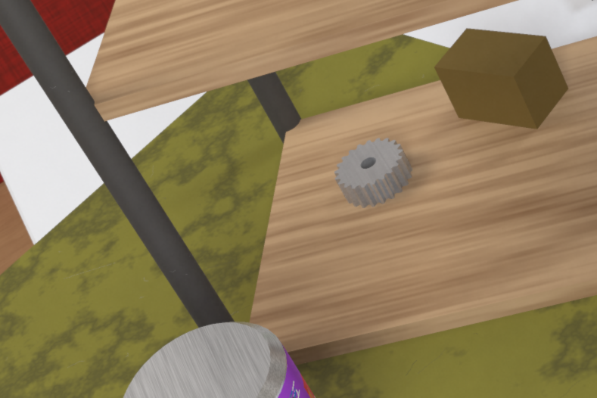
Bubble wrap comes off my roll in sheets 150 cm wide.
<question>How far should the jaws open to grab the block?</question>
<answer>Approx. 4.4 cm</answer>
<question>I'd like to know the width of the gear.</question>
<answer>Approx. 3.5 cm</answer>
